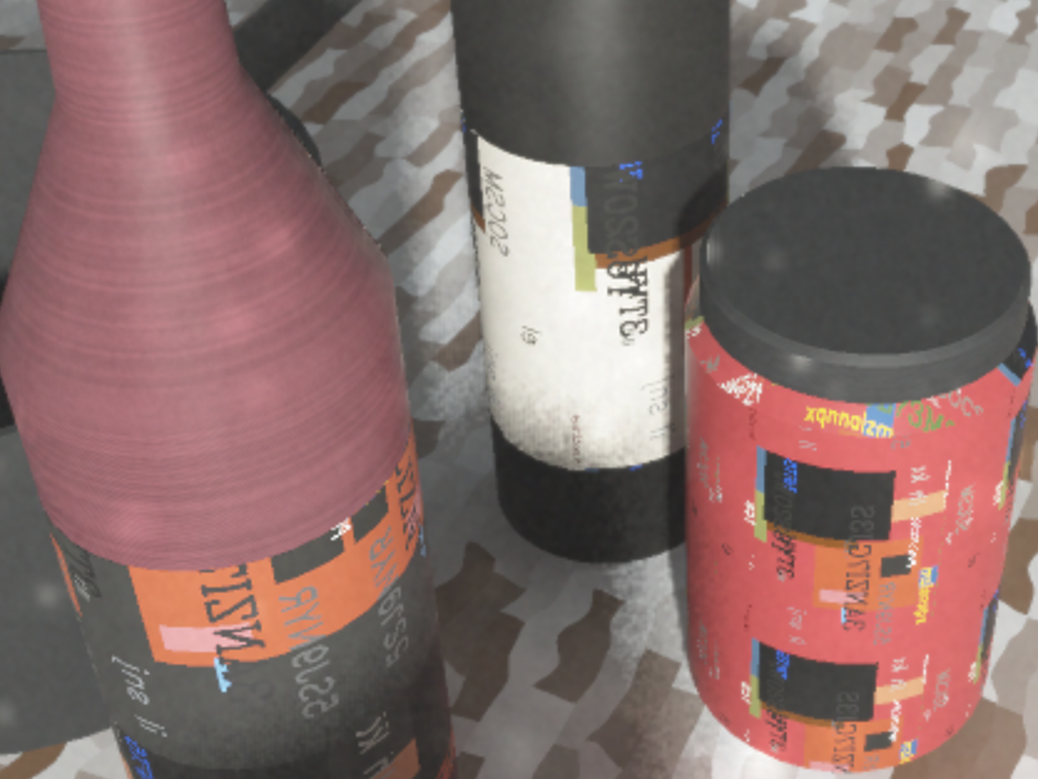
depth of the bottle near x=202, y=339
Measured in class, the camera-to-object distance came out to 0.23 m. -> 0.23 m
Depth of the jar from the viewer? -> about 0.3 m
